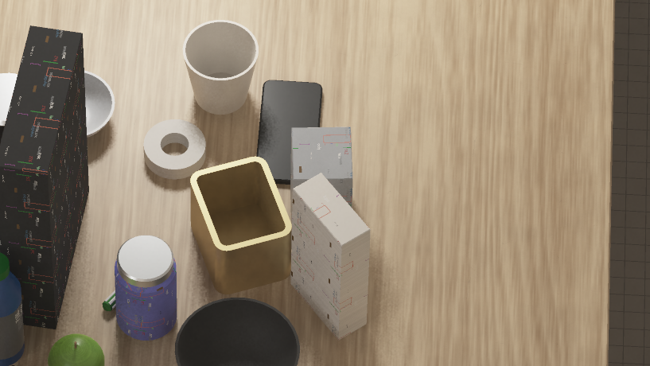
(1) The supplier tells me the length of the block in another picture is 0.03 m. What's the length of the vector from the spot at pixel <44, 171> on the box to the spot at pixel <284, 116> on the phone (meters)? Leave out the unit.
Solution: 0.48
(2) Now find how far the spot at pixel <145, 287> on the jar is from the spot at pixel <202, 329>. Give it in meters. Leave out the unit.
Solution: 0.1
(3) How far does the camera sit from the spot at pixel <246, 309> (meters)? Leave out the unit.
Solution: 5.18
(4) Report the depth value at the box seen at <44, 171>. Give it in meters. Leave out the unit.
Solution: 4.97
